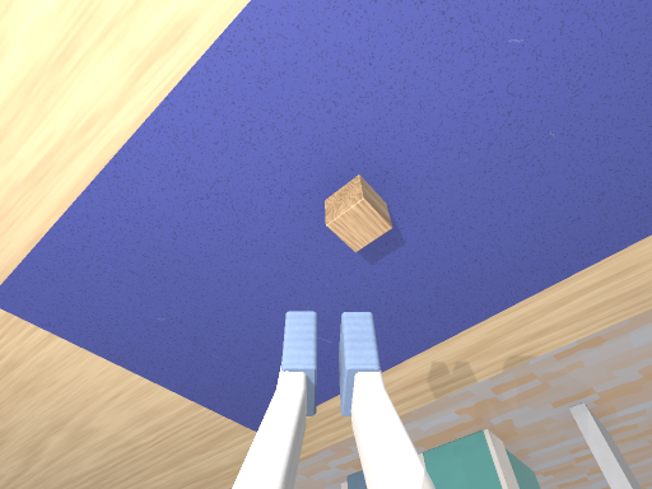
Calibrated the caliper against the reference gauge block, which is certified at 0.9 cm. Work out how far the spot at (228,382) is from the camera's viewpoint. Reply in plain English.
Approximately 37.9 cm.
